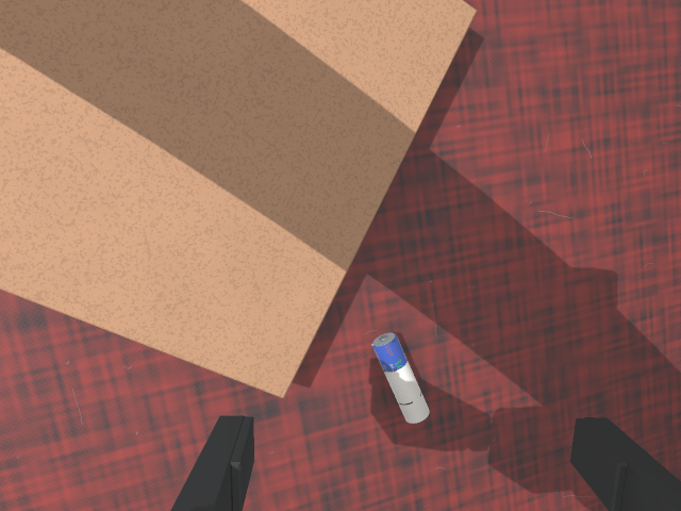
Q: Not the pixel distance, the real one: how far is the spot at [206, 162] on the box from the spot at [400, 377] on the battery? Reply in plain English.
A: About 0.146 meters.
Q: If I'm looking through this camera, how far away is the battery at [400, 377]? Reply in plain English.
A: 0.258 meters from the camera.
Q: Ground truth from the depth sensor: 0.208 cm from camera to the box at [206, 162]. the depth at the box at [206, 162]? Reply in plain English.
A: About 0.208 meters, going by the photo. Is 0.208 cm a typo?
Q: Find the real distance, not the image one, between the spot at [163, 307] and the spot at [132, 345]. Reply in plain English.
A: Approximately 0.04 meters.
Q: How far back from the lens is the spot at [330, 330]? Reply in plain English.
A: I'd say 0.26 meters.
